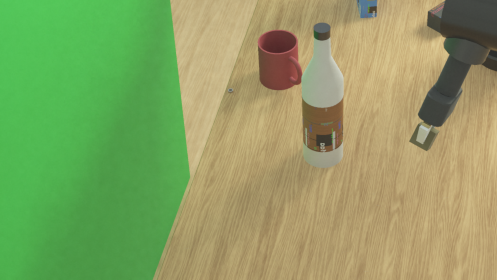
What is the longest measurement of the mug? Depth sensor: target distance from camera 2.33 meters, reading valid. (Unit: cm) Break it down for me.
Depth ≈ 233.0 cm (your figure)
Edges: (278, 29), (281, 90)
Size in the image = √((281 - 278)² + (90 - 29)²) = 61 px
Focal length ≈ 1140 px
Real size = depth × size in the image / focal length = 233.0 × 61 / 1140 = 12.5 cm
